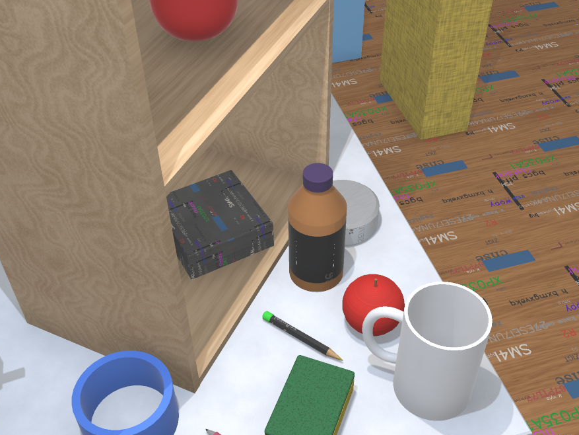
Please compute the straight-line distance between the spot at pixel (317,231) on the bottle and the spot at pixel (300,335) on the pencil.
11 centimeters.
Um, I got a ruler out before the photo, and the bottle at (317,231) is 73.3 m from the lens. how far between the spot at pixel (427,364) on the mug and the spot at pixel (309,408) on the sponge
11.6 centimeters.
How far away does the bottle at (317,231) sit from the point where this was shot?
I think there's been a mix-up: it looks like 73.3 centimeters, not 73.3 m.
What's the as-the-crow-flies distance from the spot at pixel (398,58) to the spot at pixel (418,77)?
13.9 centimeters.
